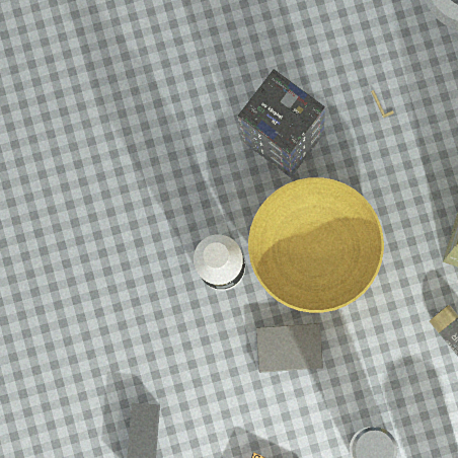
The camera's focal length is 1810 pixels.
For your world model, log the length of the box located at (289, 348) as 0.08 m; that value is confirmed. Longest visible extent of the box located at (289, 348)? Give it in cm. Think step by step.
Actual size = 8.0 cm (given)
There's nothing to calculate: the length is 8.0 cm.
